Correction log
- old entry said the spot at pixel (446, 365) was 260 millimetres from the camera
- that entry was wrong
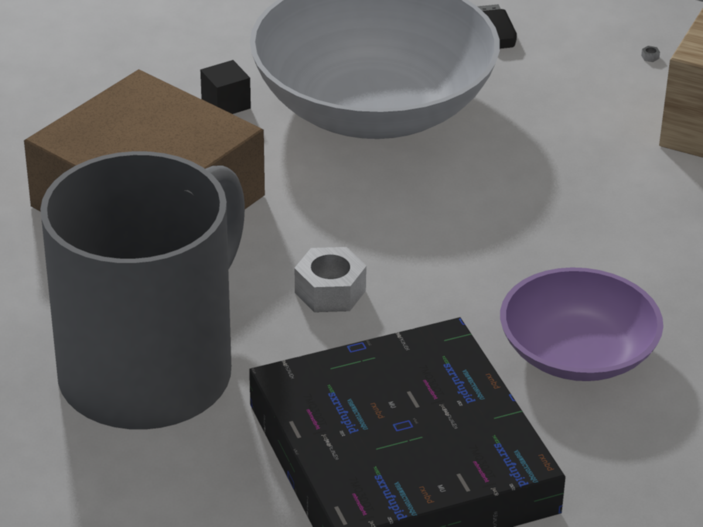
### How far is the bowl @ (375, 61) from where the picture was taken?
around 1251 millimetres

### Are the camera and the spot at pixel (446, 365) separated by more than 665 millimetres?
yes

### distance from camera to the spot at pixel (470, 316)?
around 1076 millimetres

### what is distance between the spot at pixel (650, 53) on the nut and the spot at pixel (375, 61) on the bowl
around 166 millimetres

